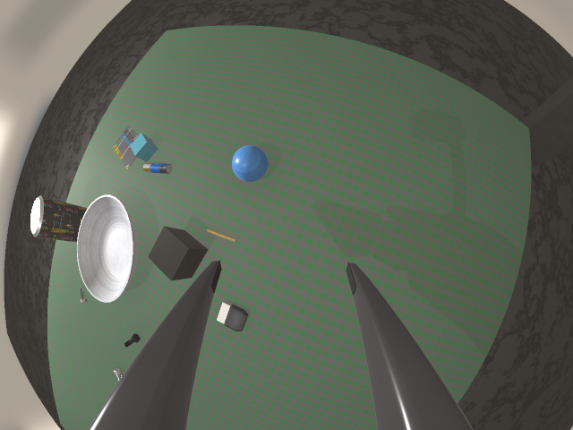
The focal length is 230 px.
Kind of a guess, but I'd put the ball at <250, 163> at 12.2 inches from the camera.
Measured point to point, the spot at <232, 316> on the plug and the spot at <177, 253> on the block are 3.8 inches apart.
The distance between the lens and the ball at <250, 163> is 9.2 inches.
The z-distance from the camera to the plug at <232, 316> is 9.5 inches.
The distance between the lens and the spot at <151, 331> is 10.4 inches.
